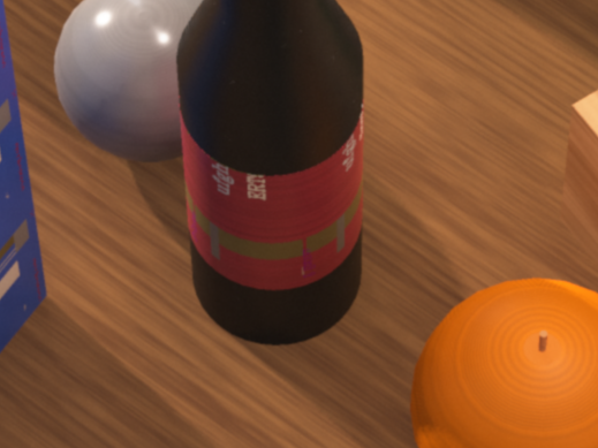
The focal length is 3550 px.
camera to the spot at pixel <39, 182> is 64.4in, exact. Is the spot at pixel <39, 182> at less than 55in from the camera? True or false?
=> false
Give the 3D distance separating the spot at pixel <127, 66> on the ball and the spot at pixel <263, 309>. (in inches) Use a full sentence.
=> Going straight from the spot at pixel <127, 66> on the ball to the spot at pixel <263, 309> covers 4.9in.
